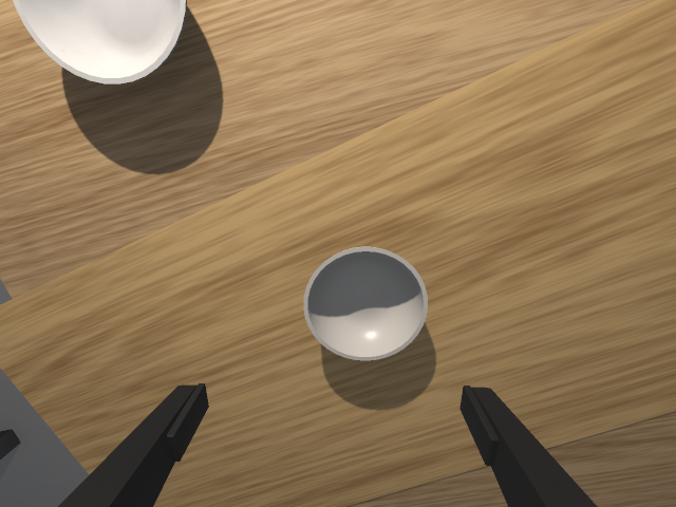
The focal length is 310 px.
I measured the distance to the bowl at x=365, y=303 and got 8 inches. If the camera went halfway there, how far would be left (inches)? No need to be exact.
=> That comes to 4 inches.
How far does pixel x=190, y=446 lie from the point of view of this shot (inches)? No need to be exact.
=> The range from the camera to pixel x=190, y=446 is 10 inches.
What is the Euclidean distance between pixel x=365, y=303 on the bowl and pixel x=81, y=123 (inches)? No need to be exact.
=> Measured in 3D, the distance from pixel x=365, y=303 on the bowl to pixel x=81, y=123 is 8 inches.
